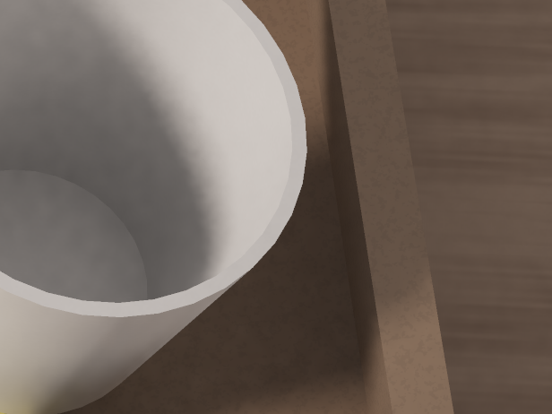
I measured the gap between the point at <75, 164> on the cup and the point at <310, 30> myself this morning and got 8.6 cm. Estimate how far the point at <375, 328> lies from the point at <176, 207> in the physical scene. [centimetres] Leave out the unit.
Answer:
4.8
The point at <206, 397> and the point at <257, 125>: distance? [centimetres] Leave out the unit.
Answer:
8.7
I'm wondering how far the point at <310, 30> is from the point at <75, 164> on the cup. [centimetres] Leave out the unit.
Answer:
8.6
